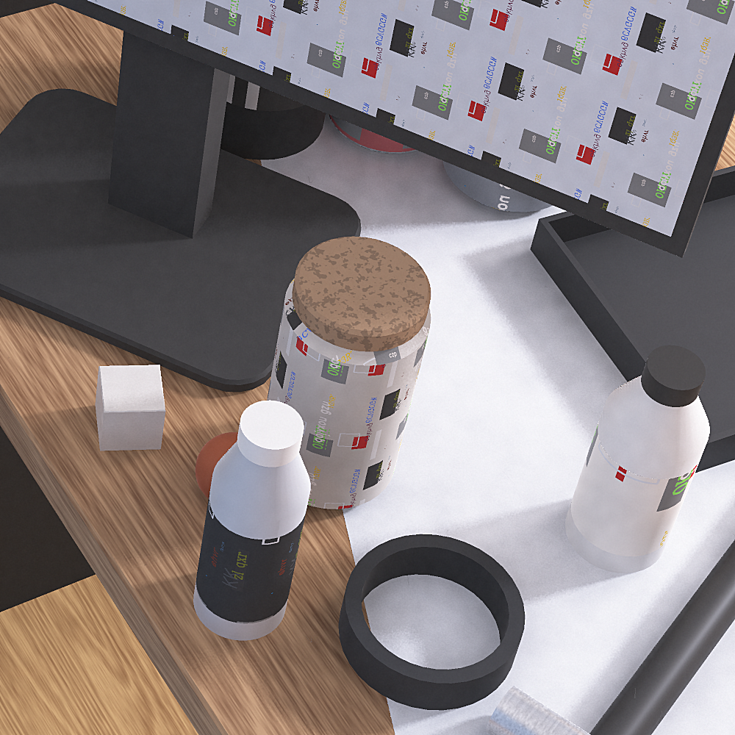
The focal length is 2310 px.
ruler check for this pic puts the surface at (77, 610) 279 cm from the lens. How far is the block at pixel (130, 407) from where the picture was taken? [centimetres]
It's 153.8 cm away.
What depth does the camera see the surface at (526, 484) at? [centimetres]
The depth is 159.8 cm.
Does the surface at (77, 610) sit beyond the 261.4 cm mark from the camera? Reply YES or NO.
YES
